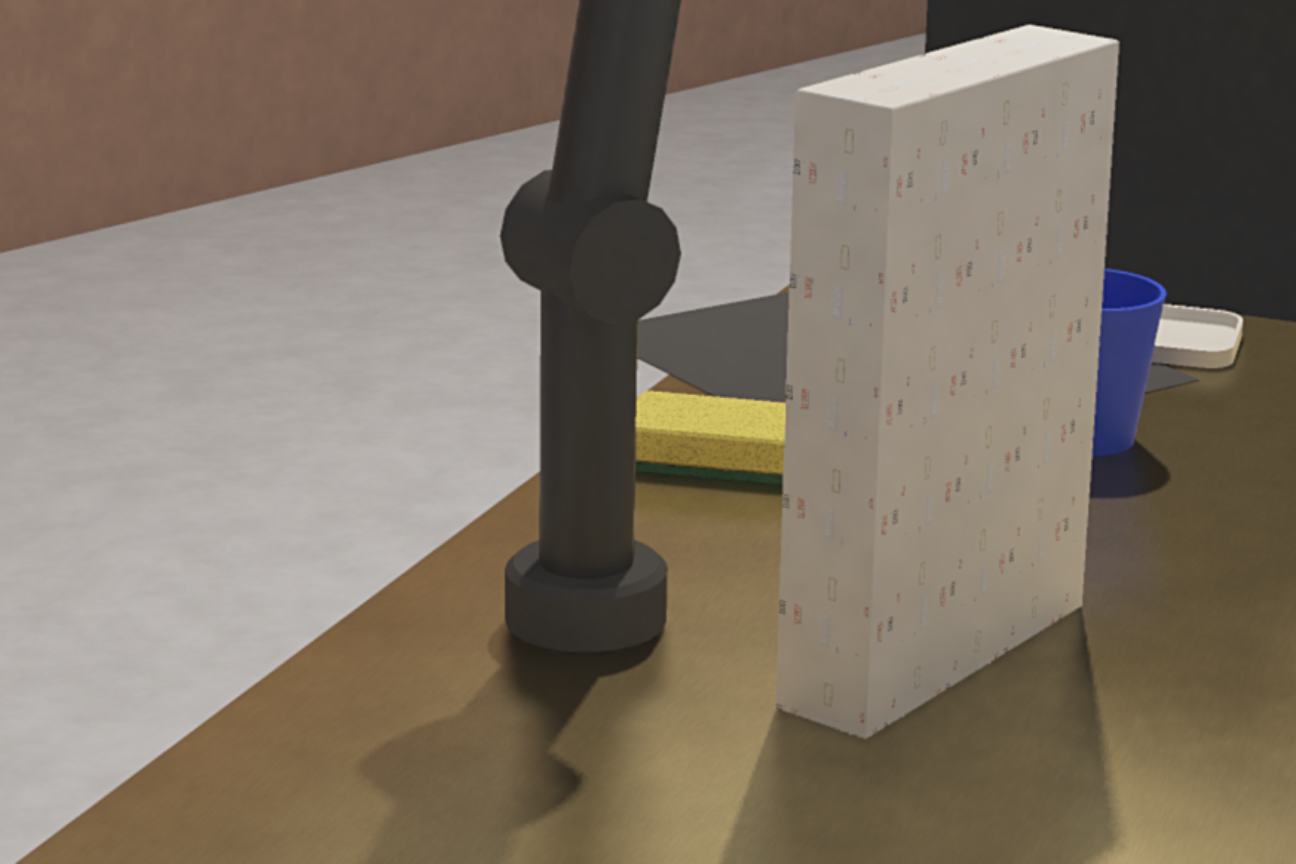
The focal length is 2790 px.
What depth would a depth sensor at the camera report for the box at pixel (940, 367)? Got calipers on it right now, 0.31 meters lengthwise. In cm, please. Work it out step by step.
Actual size = 31.0 cm (your figure)
Endpoints: (915, 707), (959, 45)
Size in pixels = √((959 − 915)² + (707 − 45)²) = 663 px
Depth = focal length × actual size ÷ size in pixels = 2790 × 31.0 ÷ 663 = 130.5 cm
